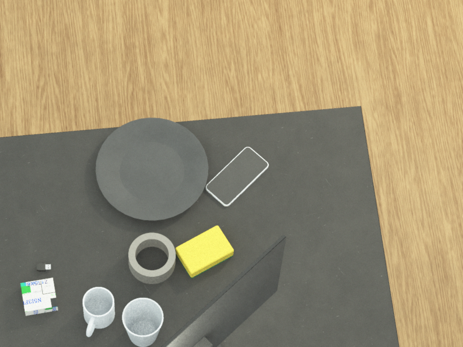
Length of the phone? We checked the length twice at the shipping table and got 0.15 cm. About 0.15 m, going by the photo. Is 0.15 cm a typo?
